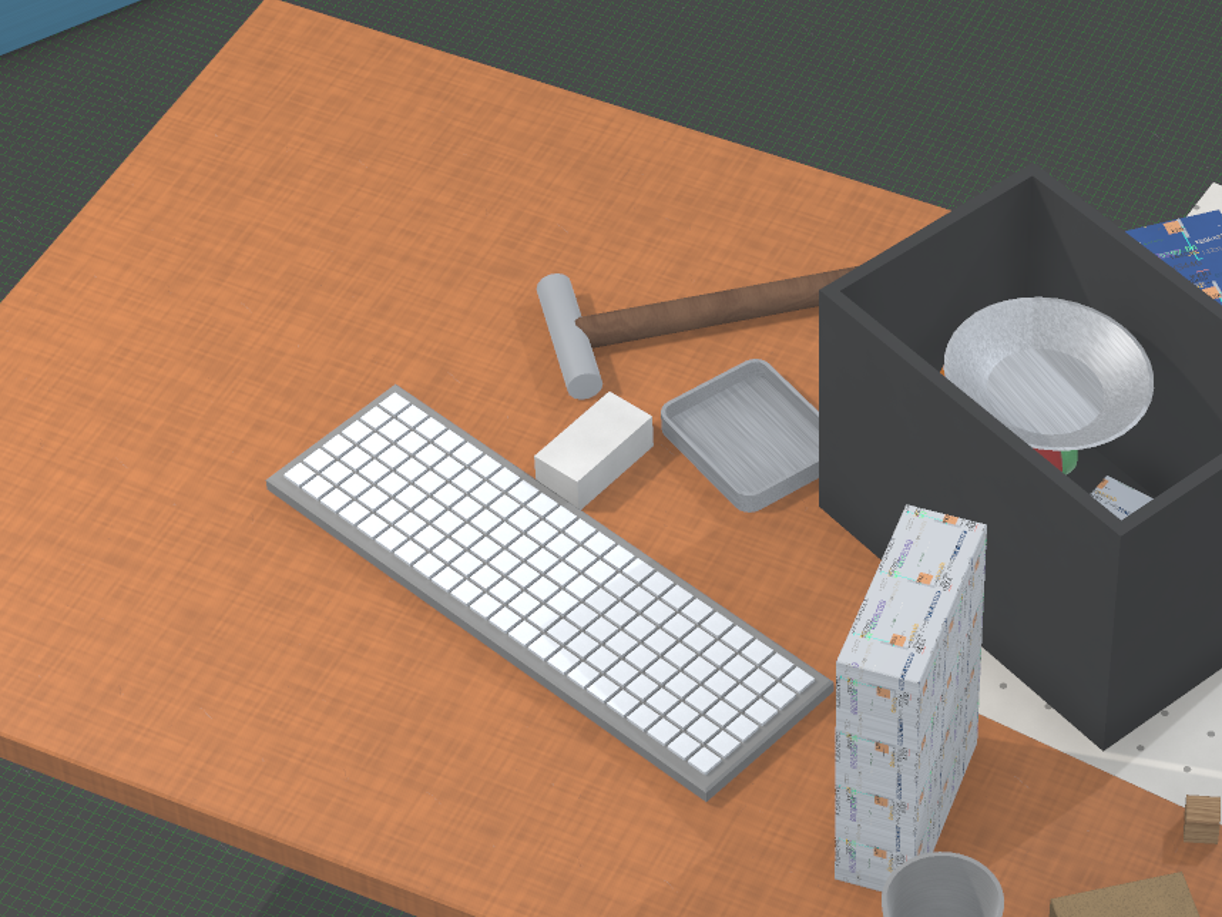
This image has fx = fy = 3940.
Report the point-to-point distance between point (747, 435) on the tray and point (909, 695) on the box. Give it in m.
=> 0.48 metres
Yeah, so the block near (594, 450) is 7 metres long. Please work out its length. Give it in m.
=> 7 metres can't be right. It looks like about 0.09 metres.
